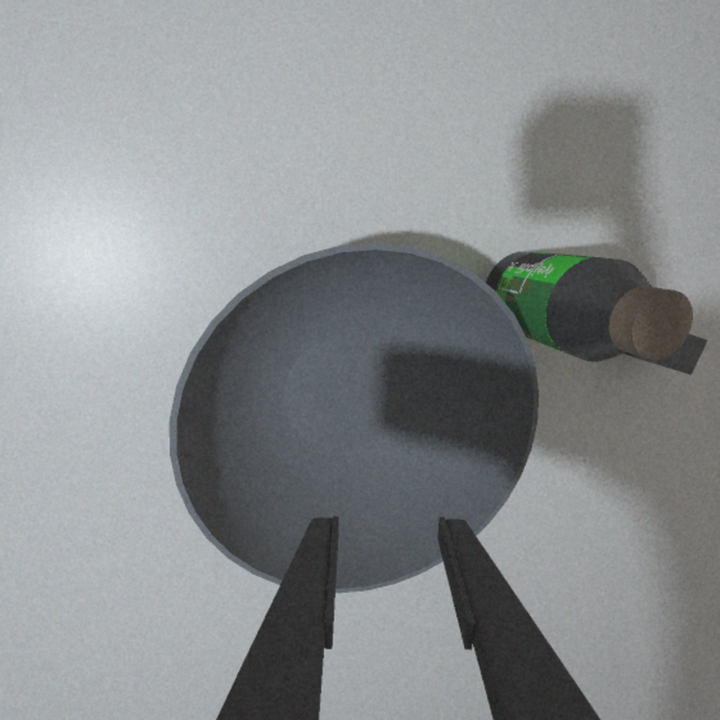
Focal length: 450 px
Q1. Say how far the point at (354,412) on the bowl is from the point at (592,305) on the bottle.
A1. 15 cm

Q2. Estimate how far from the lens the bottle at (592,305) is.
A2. 20 cm

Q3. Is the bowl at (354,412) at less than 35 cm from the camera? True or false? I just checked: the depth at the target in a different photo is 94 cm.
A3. True

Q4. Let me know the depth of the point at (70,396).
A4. 25 cm

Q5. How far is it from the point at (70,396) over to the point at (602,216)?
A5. 34 cm

